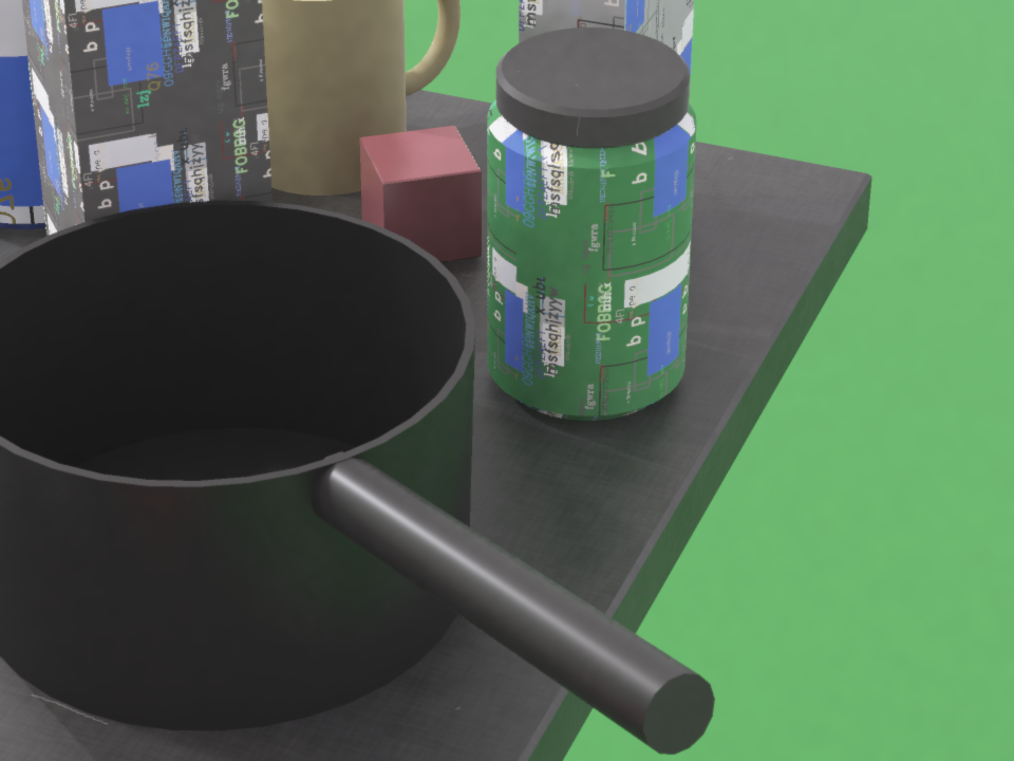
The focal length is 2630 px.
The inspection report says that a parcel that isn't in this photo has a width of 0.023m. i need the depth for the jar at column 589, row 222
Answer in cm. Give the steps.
True size ≈ 14.1 cm
Edge pixels: (592, 28), (592, 420)
Size in pixels = 420 - 28 = 392 px
Depth = focal length × true size / size in pixels = 2630 × 14.1 / 392 = 94.6 cm
